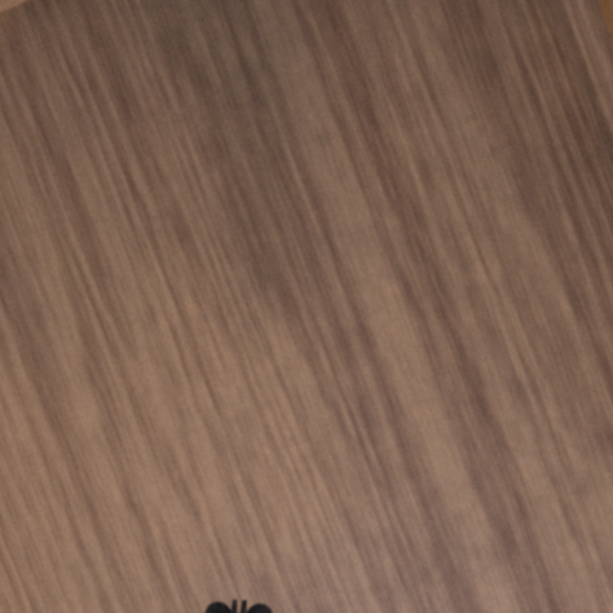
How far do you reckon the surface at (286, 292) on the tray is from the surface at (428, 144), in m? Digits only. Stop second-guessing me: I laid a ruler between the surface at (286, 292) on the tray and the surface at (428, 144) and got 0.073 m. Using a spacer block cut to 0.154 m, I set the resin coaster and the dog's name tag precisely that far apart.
0.073
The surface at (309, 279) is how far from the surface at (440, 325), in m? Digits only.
0.049
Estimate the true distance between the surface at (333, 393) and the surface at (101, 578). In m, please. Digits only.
0.113
